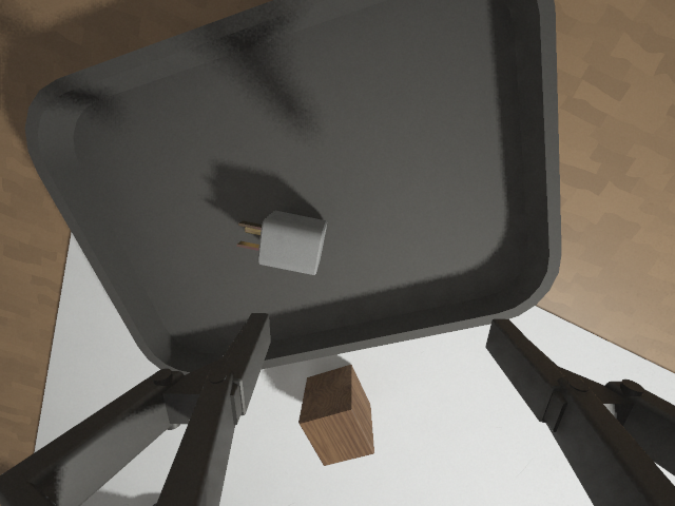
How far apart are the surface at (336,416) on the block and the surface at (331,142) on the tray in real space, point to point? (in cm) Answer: 17.3
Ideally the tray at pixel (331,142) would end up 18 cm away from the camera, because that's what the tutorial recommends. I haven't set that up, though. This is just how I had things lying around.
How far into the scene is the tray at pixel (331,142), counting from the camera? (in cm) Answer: 17.1
